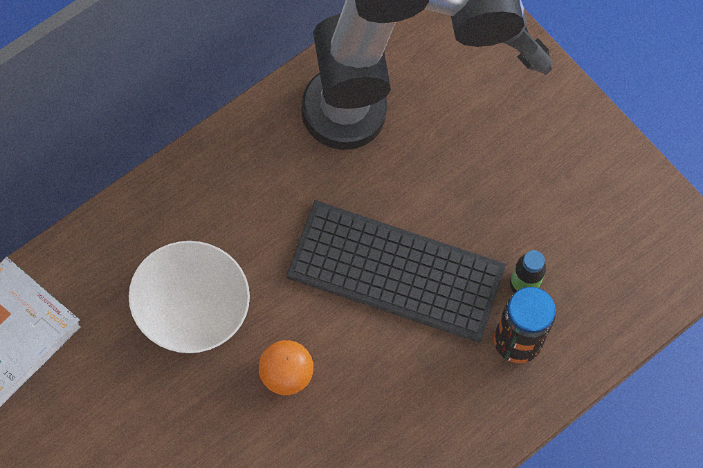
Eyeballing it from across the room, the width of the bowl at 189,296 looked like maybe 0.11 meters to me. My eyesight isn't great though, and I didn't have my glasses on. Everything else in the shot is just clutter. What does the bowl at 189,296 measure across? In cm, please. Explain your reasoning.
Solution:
Depth ≈ 290.4 cm
Opposite edges: (148, 256), (229, 337)
Span in pixels = √((229 - 148)² + (337 - 256)²) = 115 px
Focal length ≈ 2020 px
True span = depth × span in pixels / focal length = 290.4 × 115 / 2020 = 16.5 cm
